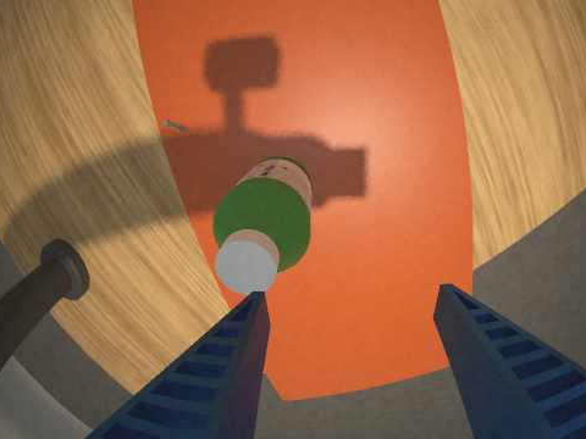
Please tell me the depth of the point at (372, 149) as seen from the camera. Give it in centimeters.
24.8
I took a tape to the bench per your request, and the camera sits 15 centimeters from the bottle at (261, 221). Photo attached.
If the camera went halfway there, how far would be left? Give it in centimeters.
7.5
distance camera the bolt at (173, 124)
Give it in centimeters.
25.1
